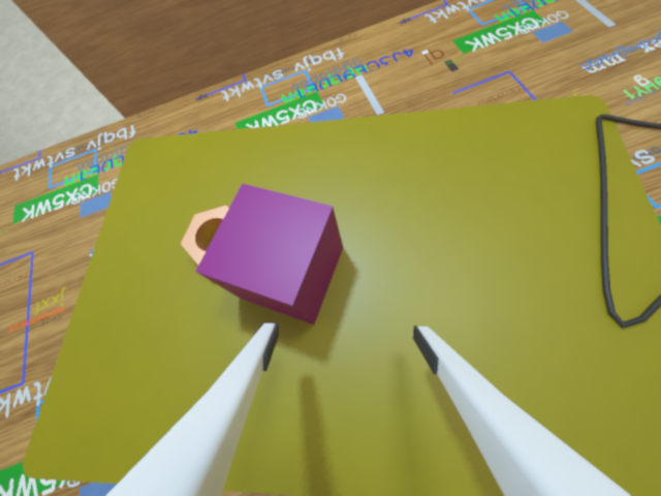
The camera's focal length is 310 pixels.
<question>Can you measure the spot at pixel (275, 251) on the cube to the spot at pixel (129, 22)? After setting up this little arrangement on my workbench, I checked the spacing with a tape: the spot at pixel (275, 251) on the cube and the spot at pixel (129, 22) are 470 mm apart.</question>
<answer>I get 470 mm.</answer>
